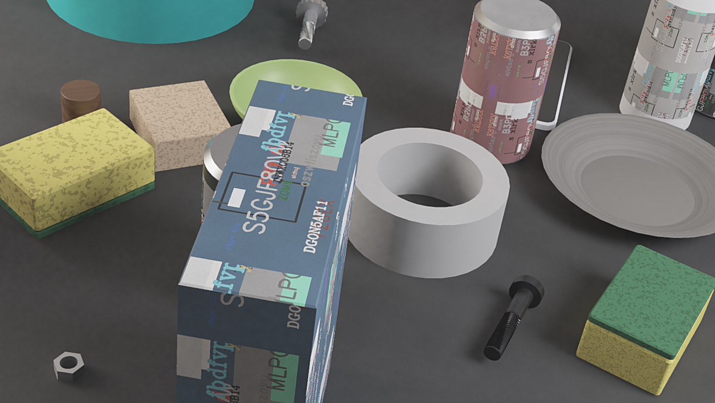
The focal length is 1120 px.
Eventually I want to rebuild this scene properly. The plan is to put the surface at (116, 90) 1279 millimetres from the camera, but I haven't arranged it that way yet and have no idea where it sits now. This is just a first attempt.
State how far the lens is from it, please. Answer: roughly 916 millimetres
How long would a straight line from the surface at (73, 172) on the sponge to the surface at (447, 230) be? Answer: roughly 258 millimetres
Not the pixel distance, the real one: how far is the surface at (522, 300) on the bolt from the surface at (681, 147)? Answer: roughly 257 millimetres
